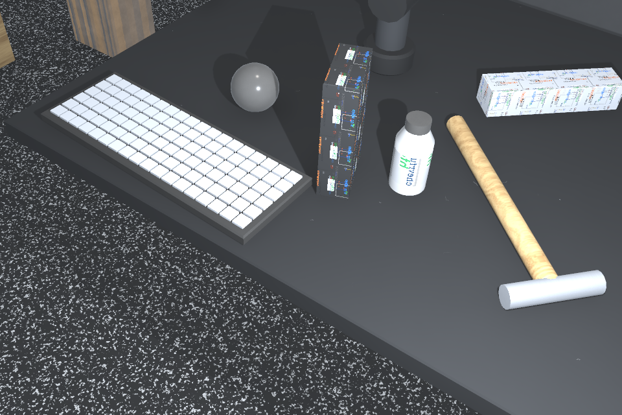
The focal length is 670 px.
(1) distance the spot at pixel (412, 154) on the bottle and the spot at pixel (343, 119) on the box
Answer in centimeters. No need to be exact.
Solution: Looks like 10 cm.
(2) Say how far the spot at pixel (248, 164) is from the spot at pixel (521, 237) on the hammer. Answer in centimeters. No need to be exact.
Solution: I get 34 cm.
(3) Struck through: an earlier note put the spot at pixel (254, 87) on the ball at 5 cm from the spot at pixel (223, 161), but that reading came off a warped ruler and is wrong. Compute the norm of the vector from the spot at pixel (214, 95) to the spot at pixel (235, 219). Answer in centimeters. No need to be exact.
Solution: Around 27 cm.
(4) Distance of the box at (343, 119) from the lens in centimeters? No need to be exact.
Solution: About 74 cm from the camera.
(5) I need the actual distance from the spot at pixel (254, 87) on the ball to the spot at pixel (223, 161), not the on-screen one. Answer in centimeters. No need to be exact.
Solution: Just about 12 cm.
